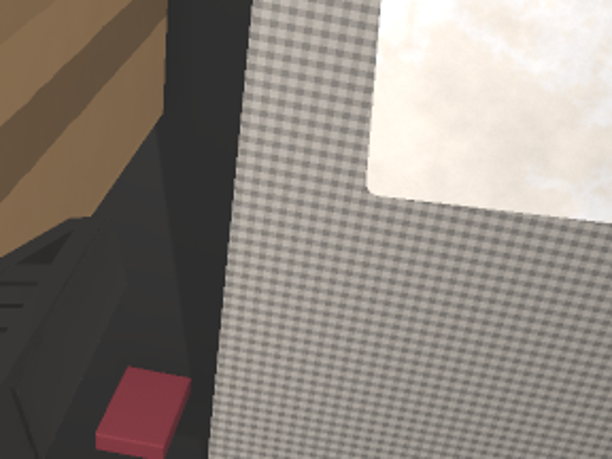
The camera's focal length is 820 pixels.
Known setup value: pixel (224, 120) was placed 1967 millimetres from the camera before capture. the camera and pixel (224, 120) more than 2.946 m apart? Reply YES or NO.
NO
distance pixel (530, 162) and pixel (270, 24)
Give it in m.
0.268 m
